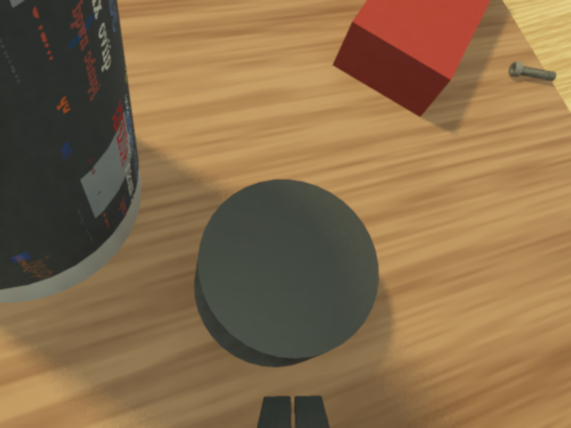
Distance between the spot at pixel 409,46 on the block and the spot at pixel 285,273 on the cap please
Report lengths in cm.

9.6 centimeters

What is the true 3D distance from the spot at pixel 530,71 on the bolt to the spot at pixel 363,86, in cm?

7.7 centimeters

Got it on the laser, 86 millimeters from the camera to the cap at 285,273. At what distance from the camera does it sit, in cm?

8.6 centimeters

